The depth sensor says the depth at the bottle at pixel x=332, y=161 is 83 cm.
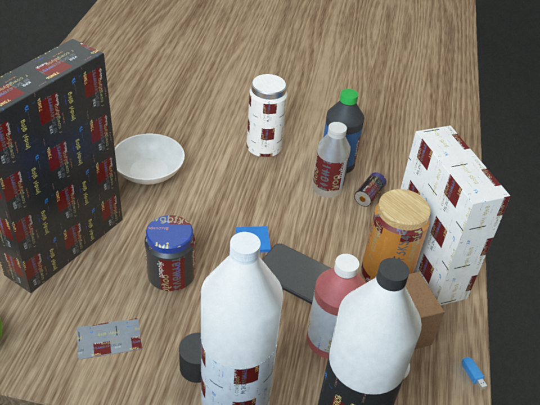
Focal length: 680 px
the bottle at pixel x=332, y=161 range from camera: 83 cm
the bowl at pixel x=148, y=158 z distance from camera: 89.8 cm
